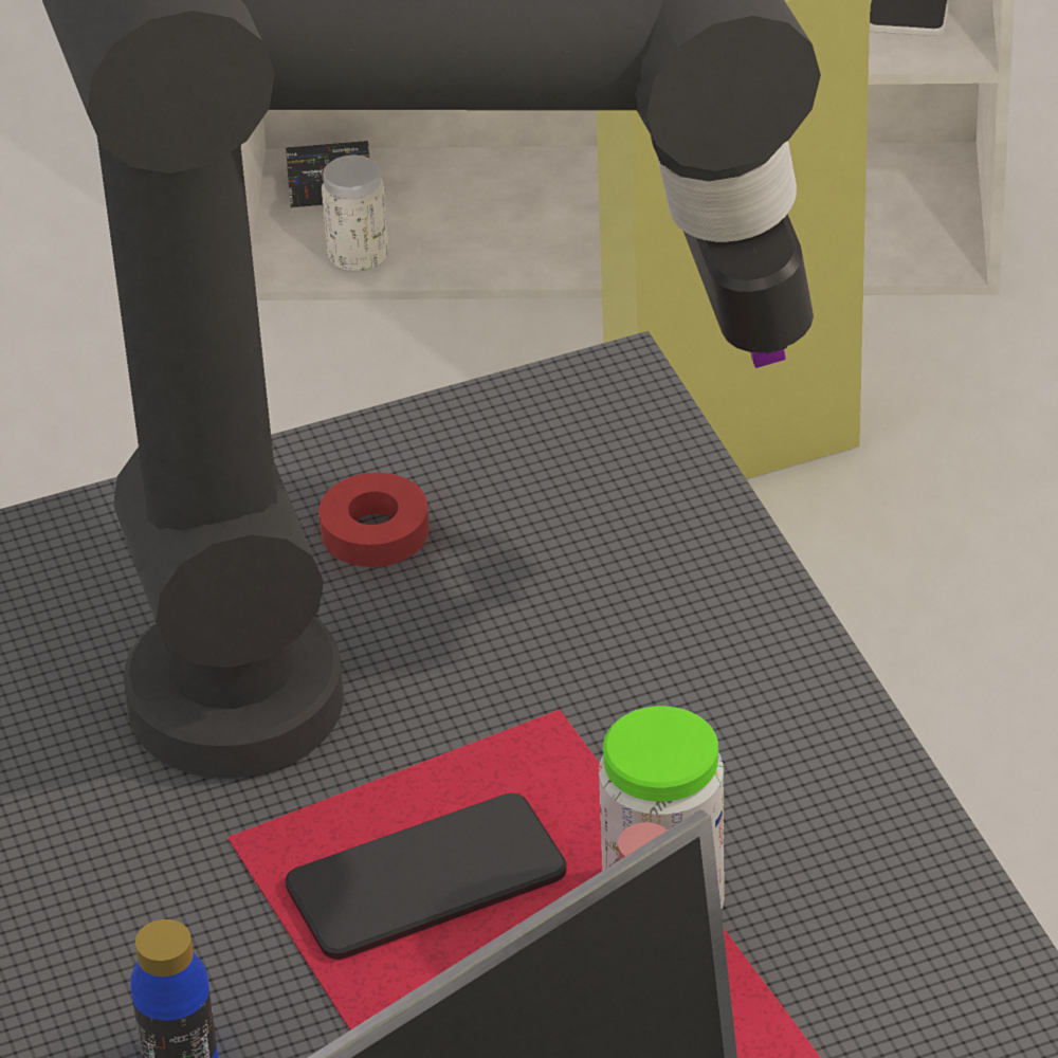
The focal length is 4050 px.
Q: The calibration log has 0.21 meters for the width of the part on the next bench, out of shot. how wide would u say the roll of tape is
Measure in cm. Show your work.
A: Depth ≈ 255.4 cm
Opposite edges: (320, 524), (427, 515)
Apparent size = √((427 - 320)² + (524 - 515)²) = 107 px
Actual size = depth × apparent size / focal length = 255.4 × 107 / 4050 = 6.7 cm
